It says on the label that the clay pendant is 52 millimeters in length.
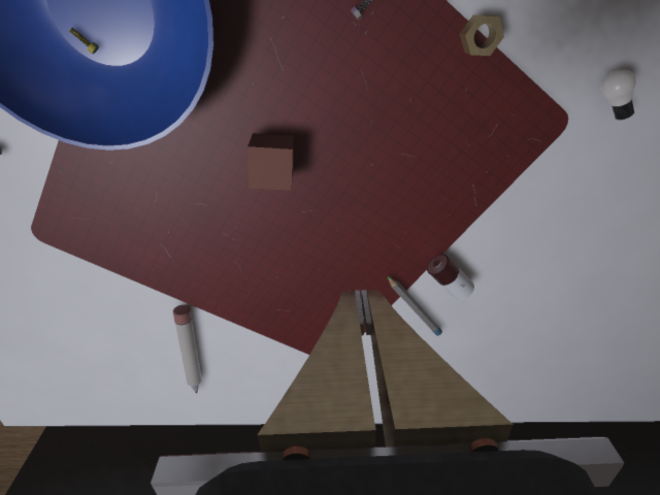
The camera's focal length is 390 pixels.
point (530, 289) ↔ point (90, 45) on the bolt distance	477 millimeters
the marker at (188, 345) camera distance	445 millimeters
